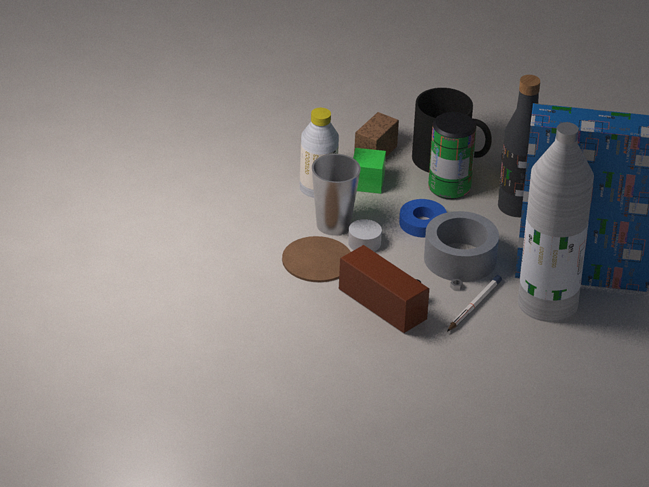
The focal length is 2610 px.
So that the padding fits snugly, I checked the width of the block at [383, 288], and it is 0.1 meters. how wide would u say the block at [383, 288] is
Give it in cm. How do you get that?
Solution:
Physical span = 10.0 cm (as stated)
There's nothing to calculate: the width is 10.0 cm.
